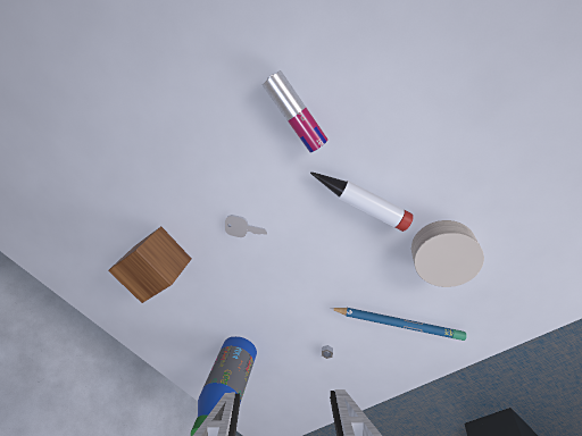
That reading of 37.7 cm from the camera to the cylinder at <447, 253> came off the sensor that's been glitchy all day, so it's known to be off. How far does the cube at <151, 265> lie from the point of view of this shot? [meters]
0.332 m.
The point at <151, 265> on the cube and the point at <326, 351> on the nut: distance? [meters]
~0.212 m
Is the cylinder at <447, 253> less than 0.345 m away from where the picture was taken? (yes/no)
Yes.
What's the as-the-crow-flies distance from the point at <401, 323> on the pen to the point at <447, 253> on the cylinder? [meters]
Roughly 0.1 m in a straight line.
